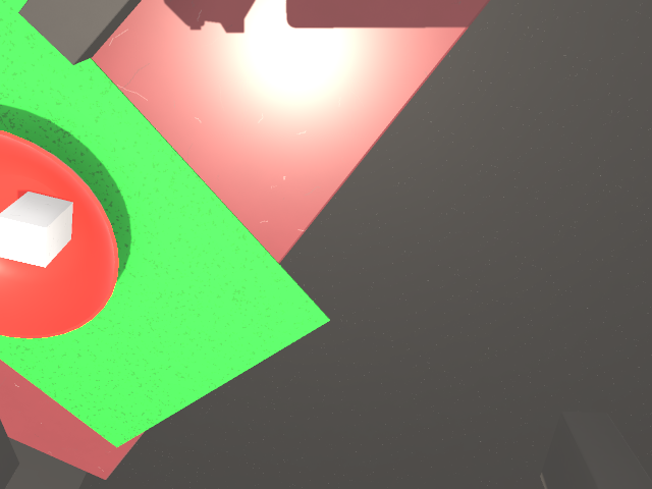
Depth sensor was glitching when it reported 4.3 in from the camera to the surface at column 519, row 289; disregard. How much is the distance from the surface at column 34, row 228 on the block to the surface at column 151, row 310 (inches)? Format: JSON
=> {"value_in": 5.3}
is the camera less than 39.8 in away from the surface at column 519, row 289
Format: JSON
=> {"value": false}
